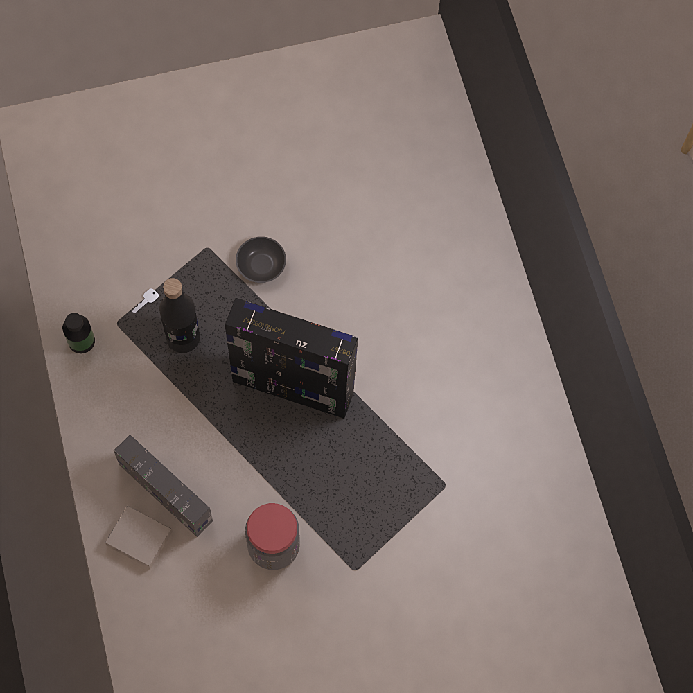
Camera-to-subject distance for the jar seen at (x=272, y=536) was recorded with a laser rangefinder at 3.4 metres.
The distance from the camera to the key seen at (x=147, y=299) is 3.8 metres.
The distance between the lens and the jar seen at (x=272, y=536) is 3.4 metres.
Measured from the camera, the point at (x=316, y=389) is 3.5 metres away.
